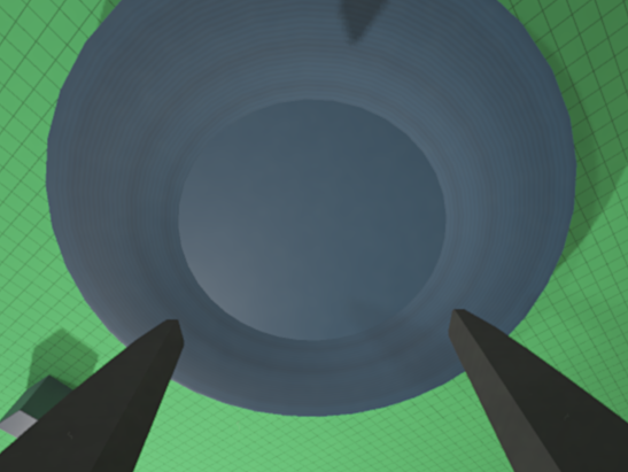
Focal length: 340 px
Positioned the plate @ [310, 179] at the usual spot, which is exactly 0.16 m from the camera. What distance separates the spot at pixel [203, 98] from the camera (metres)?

0.14 m.

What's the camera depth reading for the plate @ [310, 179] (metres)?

0.16 m.

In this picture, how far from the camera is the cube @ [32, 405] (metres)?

0.205 m.

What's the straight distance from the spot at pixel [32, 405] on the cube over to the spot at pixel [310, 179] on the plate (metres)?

0.217 m.

